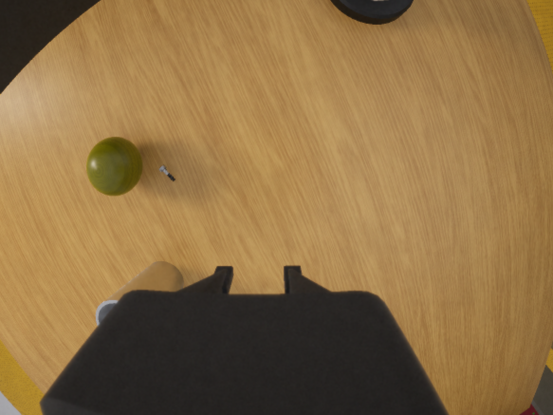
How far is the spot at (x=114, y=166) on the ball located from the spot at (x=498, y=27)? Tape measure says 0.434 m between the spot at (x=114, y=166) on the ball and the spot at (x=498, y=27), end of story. 0.434 m.
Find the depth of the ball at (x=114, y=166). About 0.215 m.
